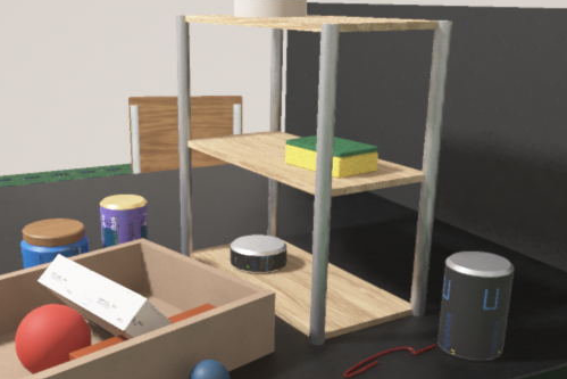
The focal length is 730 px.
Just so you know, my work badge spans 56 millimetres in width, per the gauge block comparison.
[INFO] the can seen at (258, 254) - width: 80 millimetres.
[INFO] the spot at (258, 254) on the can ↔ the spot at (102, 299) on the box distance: 328 millimetres.
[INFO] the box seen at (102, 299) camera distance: 780 millimetres.
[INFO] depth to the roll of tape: 948 millimetres.
